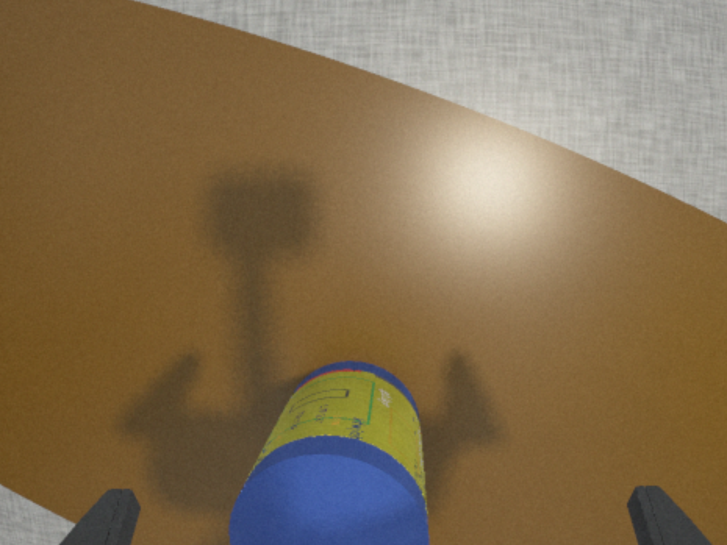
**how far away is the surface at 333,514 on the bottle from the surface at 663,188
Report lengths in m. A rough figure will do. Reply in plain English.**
Just about 0.21 m.

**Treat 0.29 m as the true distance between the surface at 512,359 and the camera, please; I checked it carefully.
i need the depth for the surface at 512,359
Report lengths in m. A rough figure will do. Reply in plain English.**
Depth: 0.29 m.

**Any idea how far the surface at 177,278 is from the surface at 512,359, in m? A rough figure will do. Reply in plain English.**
I get 0.17 m.

